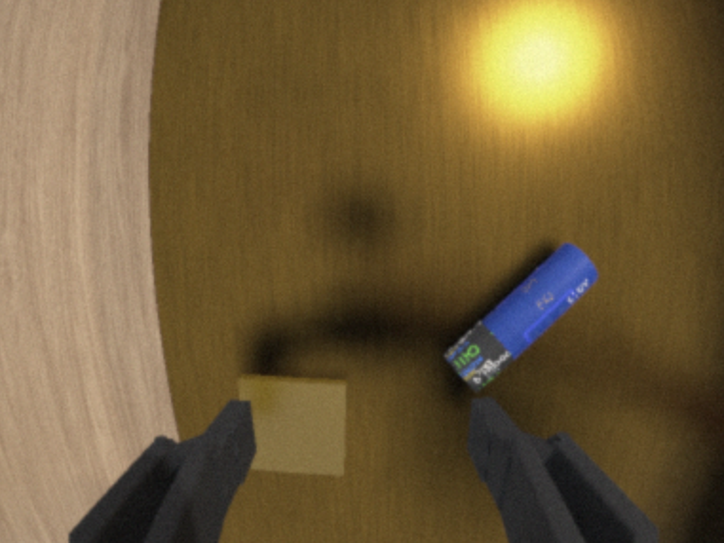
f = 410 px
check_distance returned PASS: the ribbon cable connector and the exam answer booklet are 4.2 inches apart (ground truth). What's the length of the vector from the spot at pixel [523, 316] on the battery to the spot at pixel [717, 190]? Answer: 5.7 inches
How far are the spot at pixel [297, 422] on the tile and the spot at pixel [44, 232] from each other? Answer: 40.7 inches
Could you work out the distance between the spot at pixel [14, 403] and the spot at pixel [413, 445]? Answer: 52.3 inches
